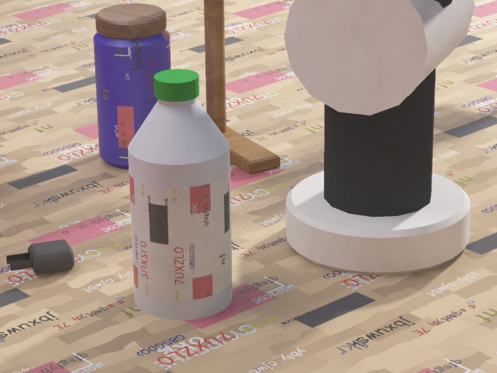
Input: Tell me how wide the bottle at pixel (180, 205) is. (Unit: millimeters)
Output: Maybe 68 millimetres.
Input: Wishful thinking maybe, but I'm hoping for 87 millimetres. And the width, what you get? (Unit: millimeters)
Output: 68 millimetres, roughly.
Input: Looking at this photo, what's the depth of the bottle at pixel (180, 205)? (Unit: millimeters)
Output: It's 1115 millimetres away.
